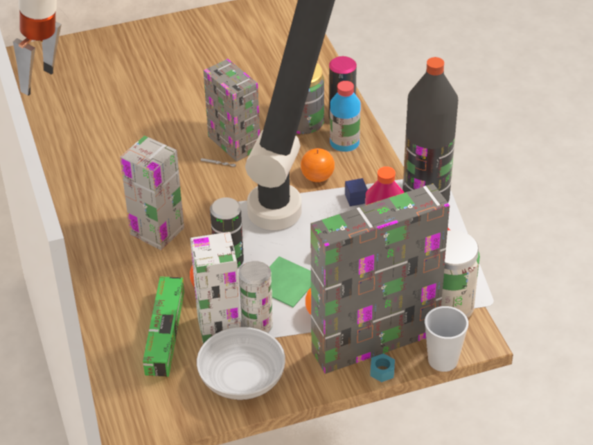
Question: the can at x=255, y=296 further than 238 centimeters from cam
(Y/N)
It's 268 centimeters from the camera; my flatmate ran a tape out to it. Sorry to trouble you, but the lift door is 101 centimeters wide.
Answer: Y

